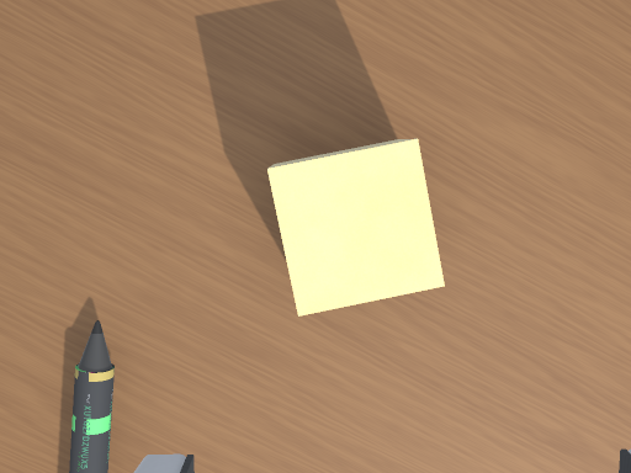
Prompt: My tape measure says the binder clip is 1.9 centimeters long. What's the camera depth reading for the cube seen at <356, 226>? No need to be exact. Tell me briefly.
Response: Somewhere near 28 centimeters.

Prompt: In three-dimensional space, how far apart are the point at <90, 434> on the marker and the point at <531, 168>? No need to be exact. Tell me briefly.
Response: ~25 centimeters

